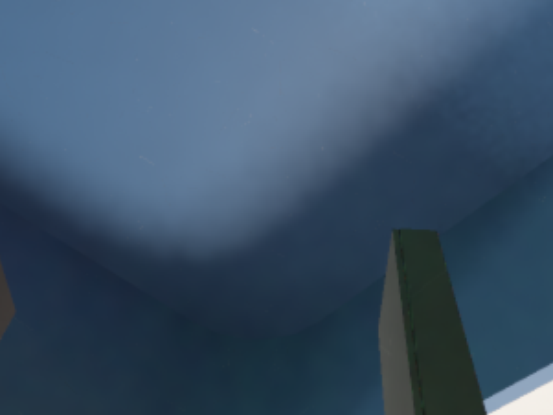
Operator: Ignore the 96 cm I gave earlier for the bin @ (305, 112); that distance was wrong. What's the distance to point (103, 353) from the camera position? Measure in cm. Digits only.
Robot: 19.8
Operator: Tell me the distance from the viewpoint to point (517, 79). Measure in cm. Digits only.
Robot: 16.6
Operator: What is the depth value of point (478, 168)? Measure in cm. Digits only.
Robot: 18.3
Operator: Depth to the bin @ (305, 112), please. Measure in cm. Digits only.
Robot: 17.7
